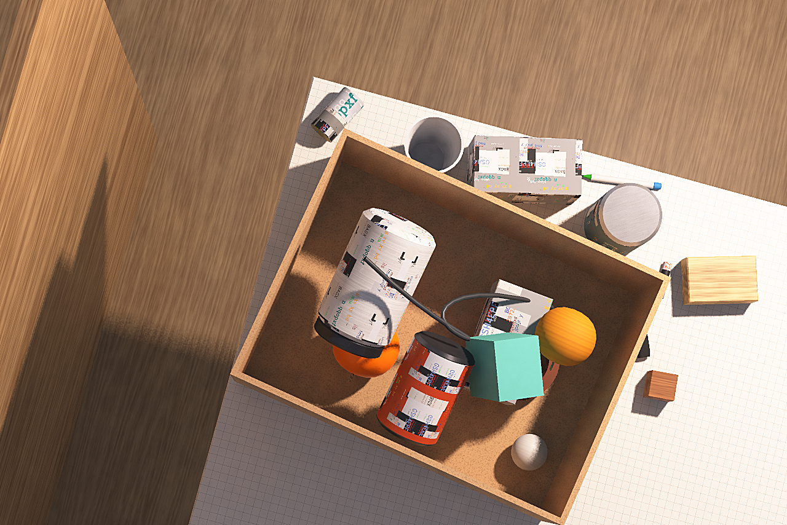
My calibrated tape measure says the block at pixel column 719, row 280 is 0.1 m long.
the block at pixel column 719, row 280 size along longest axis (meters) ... 0.1
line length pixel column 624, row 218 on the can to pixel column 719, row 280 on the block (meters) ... 0.2
